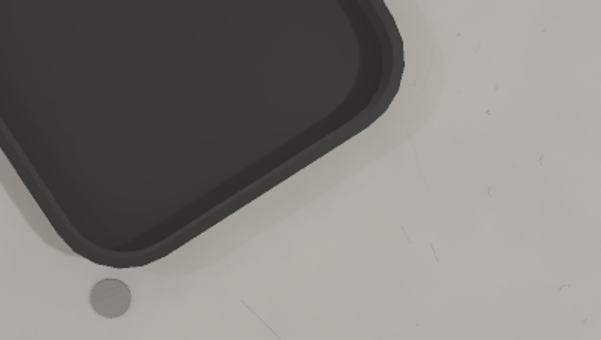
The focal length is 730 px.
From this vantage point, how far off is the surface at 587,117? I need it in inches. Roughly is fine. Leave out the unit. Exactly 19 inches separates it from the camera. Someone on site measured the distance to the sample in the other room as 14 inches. 19
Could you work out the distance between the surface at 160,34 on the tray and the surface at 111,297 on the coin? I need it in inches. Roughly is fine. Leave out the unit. 6
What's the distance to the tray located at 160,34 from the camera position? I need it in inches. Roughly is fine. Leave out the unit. 17
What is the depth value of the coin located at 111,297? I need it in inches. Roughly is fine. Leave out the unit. 17
